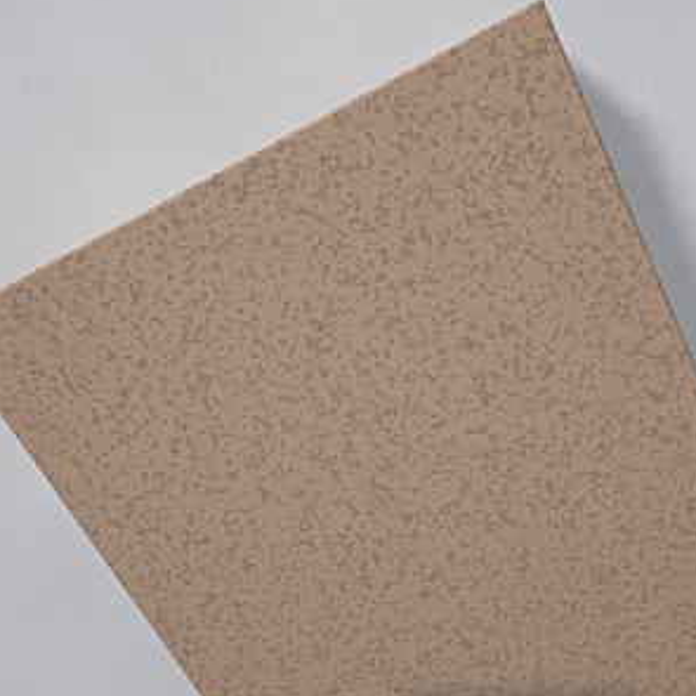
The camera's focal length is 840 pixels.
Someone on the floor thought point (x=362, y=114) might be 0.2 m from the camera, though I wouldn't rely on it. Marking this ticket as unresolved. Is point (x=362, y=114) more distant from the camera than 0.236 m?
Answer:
Nope
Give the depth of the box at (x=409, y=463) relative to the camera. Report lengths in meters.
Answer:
~0.192 m
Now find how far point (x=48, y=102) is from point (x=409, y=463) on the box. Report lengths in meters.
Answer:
~0.118 m
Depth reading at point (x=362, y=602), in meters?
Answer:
~0.201 m
